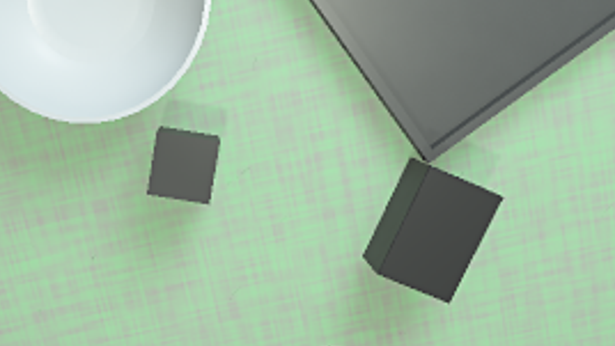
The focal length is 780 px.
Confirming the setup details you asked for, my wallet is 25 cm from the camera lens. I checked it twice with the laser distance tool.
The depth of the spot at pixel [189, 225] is 46.8 cm.
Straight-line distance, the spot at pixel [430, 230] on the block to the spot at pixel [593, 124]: 12.5 cm.
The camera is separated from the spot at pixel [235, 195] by 46.9 cm.
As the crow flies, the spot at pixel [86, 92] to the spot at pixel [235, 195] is 10.8 cm.
